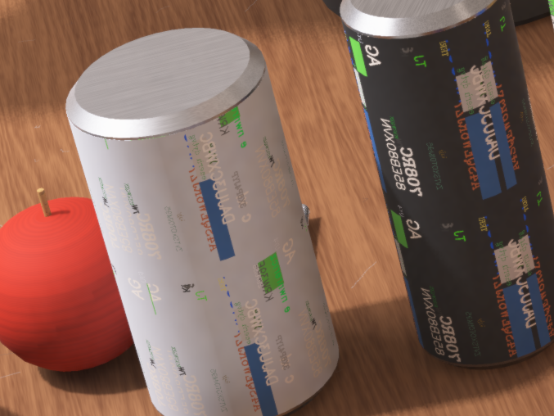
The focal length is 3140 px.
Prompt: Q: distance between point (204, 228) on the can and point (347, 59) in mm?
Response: Around 266 mm.

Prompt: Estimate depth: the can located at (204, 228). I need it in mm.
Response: Around 1000 mm.

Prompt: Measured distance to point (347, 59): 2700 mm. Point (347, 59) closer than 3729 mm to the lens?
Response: Yep.

